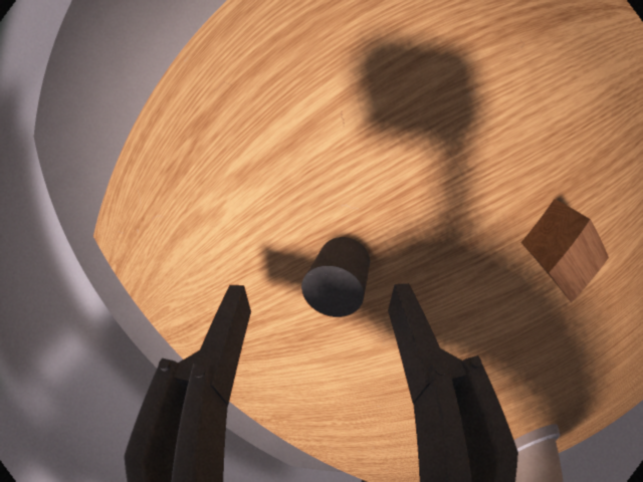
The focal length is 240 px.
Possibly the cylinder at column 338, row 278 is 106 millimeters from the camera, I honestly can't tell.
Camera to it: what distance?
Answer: about 99 millimeters
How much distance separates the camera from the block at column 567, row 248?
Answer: about 64 millimeters
